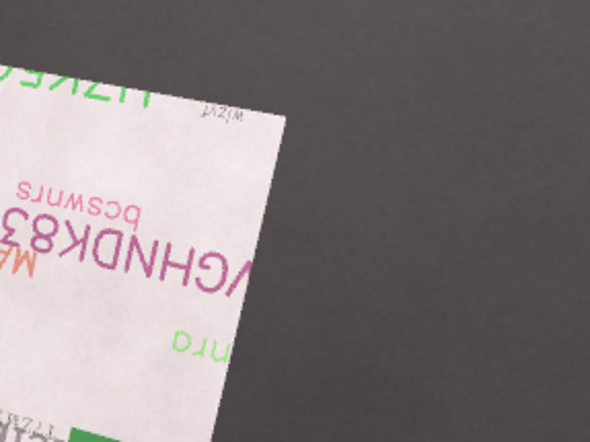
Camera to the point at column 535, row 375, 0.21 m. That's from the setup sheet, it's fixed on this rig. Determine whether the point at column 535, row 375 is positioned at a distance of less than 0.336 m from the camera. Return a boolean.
true

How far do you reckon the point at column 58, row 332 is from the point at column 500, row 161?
around 0.111 m

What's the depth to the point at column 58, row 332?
around 0.216 m

